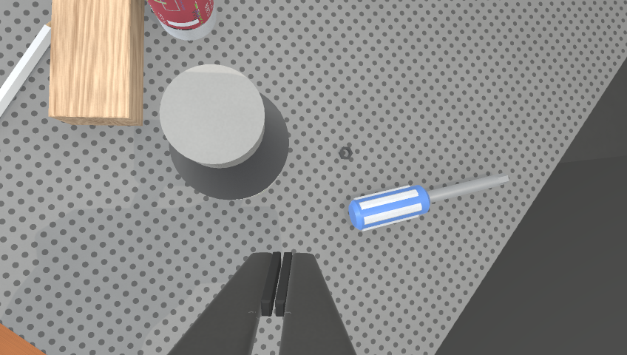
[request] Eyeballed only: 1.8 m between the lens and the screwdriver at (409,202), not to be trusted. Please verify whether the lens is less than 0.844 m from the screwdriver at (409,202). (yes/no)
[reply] yes
